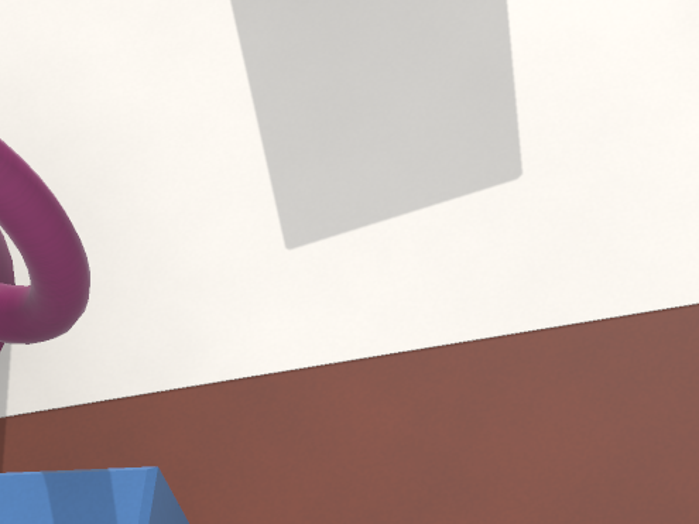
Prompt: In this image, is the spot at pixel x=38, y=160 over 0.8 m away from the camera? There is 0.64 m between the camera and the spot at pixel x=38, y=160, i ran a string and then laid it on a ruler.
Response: no

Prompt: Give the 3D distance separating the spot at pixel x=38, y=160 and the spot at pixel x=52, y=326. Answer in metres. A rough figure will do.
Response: Straight line: 0.07 m.

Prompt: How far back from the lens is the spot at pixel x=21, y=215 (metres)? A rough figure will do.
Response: 0.55 m from the camera.

